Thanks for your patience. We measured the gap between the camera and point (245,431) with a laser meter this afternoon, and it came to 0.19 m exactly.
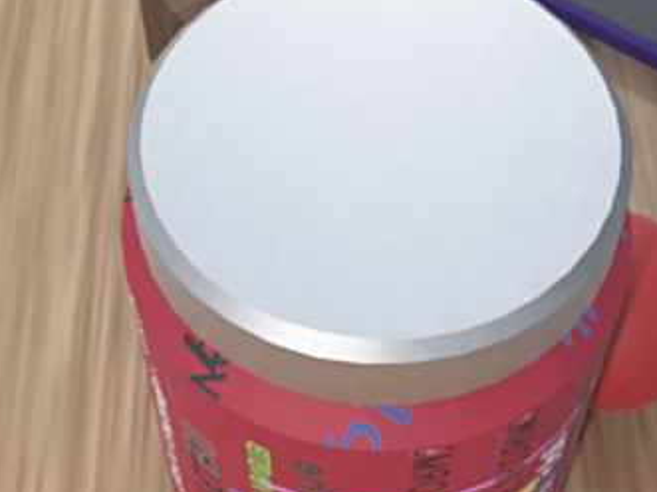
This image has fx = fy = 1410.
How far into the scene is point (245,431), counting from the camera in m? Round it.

That's 0.19 m.

